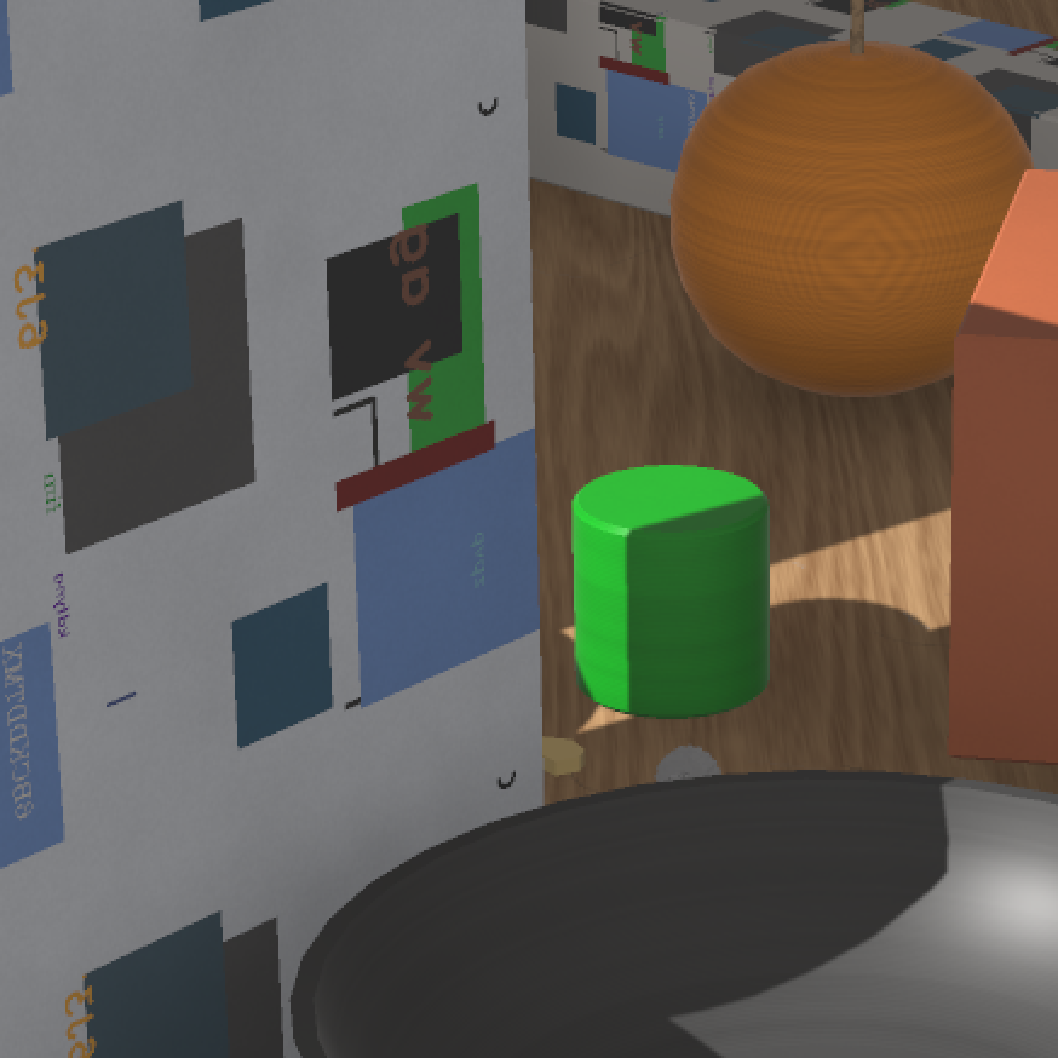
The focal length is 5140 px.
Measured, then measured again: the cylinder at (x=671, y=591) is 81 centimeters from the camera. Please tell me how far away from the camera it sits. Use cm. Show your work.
Depth = 81.0 cm (from the question)
No estimate is needed, so the answer is 81.0 cm.
